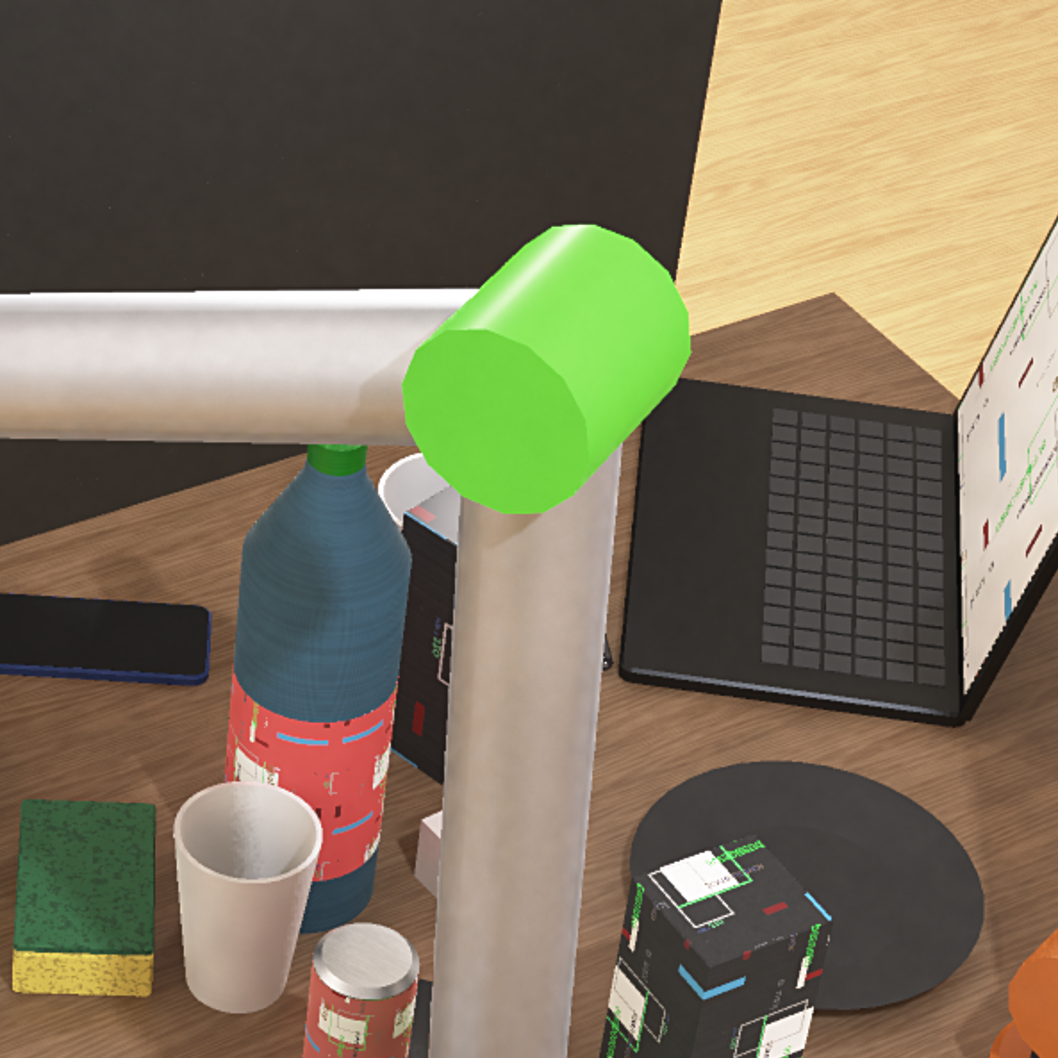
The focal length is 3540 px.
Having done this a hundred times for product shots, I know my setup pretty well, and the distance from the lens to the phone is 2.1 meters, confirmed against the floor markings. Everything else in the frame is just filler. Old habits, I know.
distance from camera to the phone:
2.1 meters
